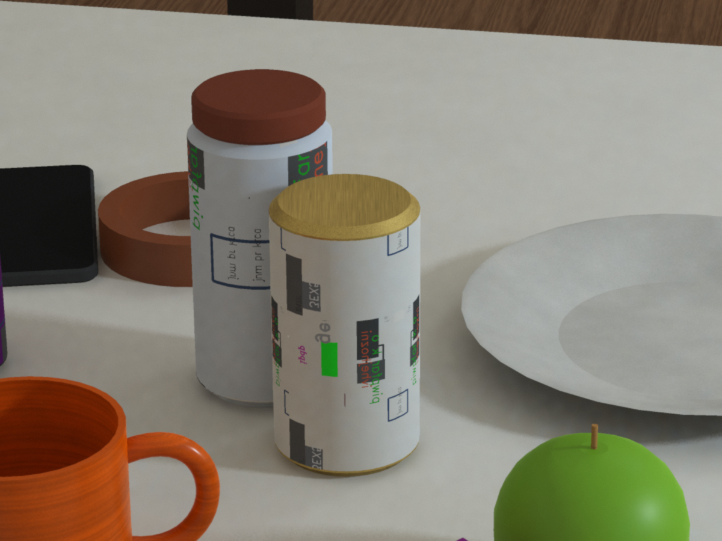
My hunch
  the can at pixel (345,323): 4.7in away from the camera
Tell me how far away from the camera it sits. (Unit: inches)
42.2

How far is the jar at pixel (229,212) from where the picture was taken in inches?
44.1

